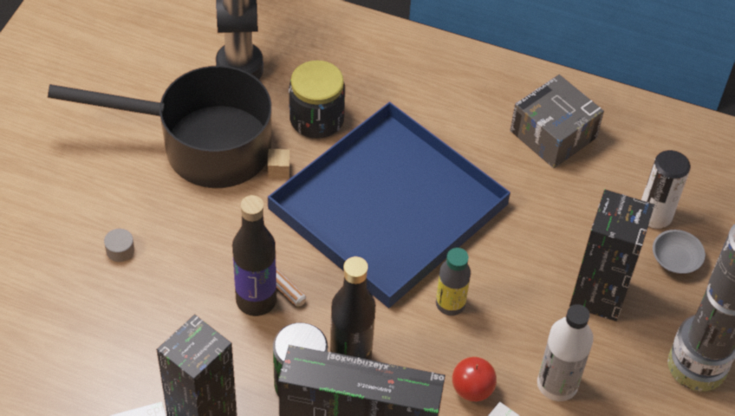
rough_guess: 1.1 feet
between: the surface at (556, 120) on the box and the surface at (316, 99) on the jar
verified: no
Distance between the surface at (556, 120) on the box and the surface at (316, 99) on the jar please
1.2 feet

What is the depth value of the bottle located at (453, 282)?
6.6 feet

